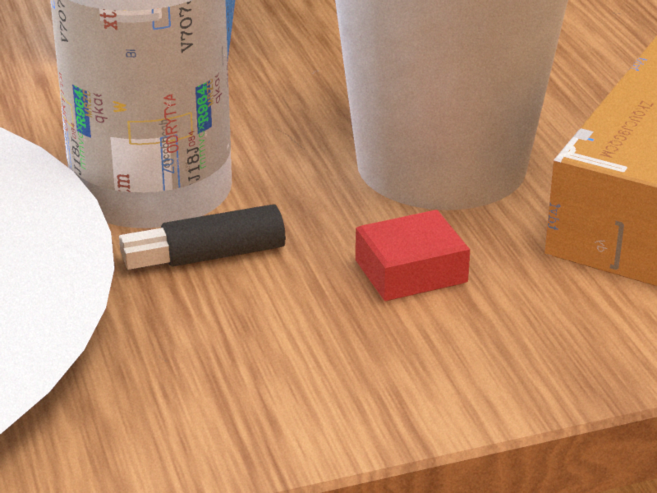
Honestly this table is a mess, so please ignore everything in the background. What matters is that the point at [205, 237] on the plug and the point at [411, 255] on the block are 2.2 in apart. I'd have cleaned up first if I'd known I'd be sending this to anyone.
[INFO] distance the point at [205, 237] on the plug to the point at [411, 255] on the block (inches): 2.2
